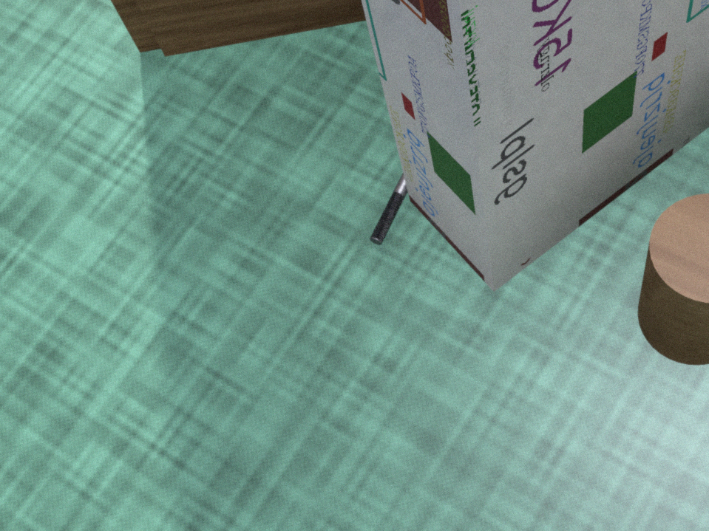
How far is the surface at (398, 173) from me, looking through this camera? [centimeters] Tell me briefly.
I'd say 33.5cm.
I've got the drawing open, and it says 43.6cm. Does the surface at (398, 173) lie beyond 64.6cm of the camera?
no
